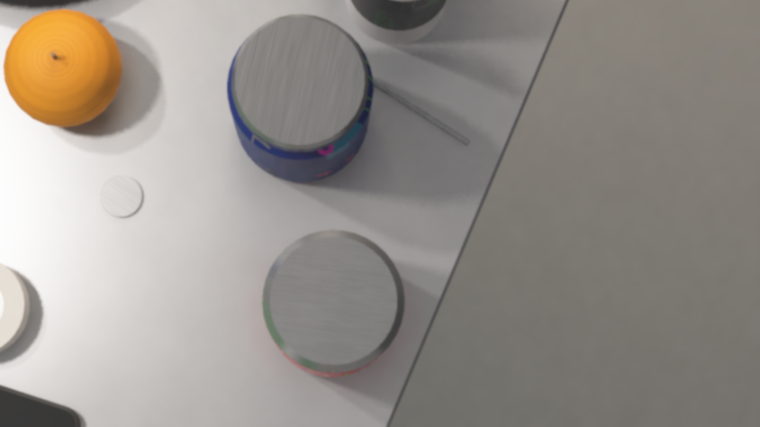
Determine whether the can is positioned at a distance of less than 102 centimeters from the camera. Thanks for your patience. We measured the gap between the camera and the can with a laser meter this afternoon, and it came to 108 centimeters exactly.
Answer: Nope.
